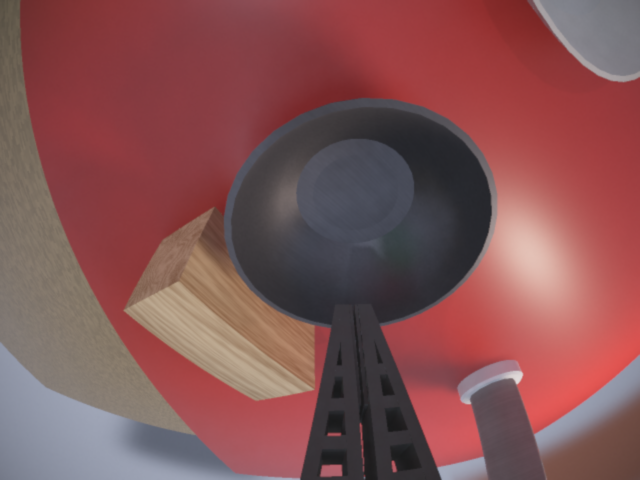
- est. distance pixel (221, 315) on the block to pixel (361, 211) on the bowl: 91 mm
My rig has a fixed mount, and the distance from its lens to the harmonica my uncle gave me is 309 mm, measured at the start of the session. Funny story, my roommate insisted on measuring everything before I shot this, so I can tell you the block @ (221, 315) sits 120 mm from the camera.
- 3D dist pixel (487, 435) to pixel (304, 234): 289 mm
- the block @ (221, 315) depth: 120 mm
